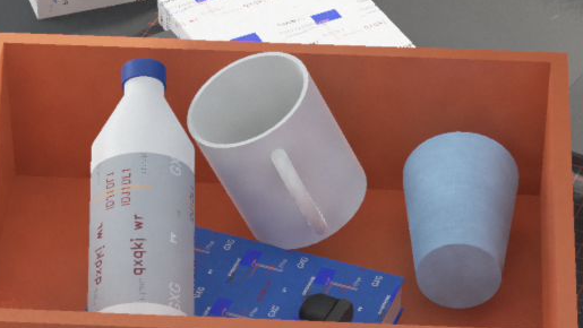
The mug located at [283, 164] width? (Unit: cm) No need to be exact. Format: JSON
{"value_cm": 9}
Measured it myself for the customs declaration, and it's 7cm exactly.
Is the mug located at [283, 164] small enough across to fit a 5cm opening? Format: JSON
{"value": false}
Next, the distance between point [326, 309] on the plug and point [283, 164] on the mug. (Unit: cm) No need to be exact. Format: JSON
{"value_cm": 8}
